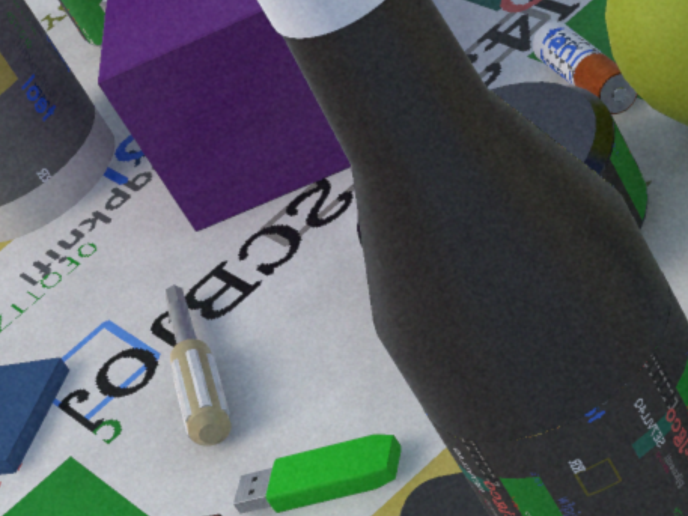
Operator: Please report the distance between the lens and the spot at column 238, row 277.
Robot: Roughly 0.856 m.
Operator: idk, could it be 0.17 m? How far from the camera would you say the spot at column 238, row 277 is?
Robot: Roughly 0.856 m.
